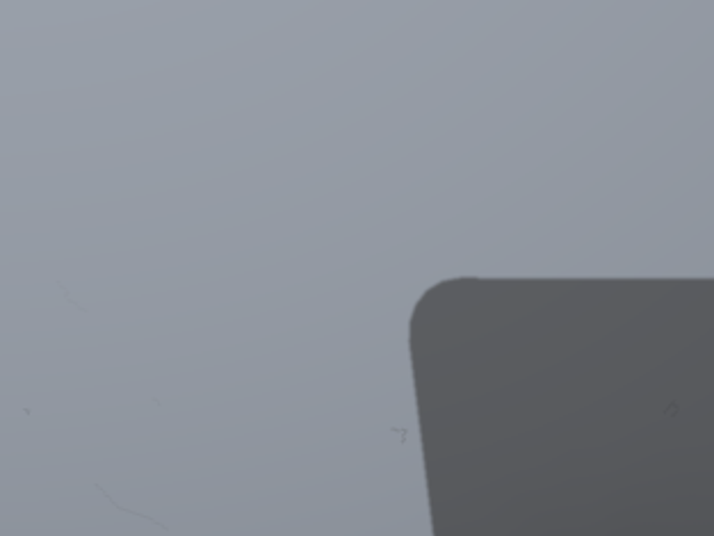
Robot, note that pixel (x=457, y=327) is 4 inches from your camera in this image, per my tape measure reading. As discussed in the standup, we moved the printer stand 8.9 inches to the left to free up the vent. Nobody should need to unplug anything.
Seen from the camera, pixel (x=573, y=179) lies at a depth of 3.7 inches.
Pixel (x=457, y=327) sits 4 inches from the camera.
